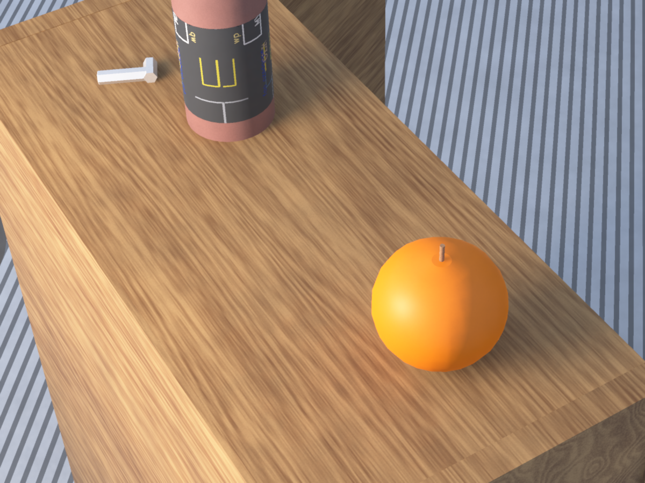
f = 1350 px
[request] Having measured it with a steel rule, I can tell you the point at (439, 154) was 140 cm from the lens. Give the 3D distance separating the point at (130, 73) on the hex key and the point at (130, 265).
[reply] 12 cm
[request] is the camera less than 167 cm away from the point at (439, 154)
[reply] yes
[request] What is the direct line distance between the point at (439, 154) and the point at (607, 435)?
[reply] 91 cm
